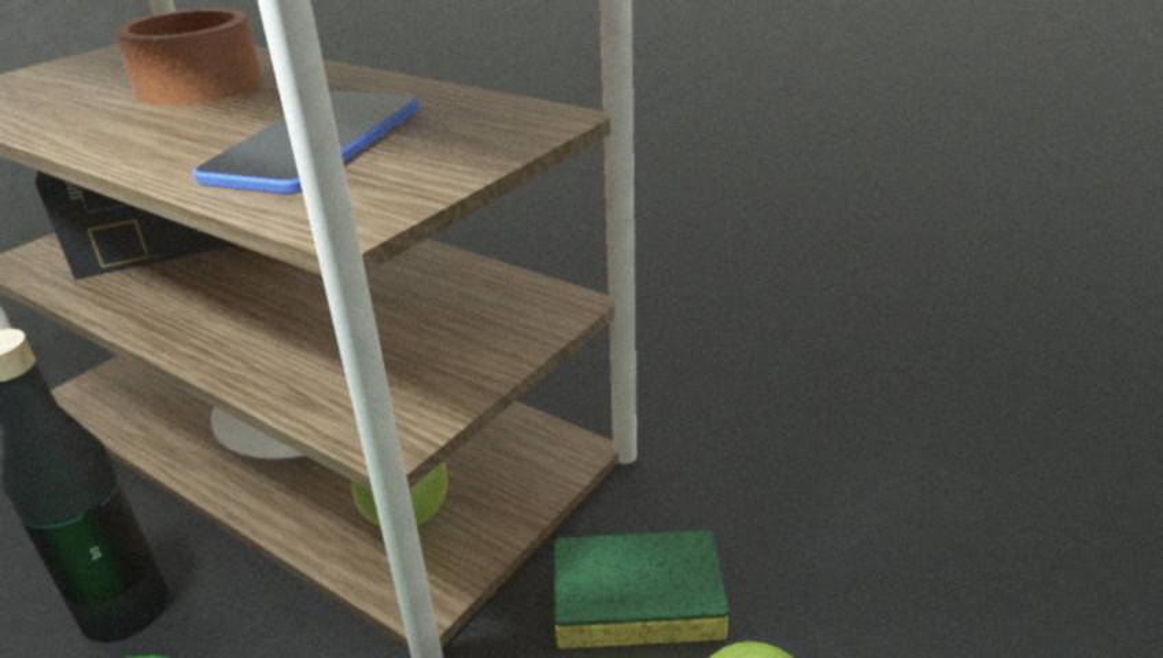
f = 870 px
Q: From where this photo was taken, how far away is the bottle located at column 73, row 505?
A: 543 mm
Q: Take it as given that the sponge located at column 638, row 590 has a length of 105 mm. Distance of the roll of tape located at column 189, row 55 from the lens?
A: 574 mm
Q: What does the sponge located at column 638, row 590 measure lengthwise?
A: 105 mm
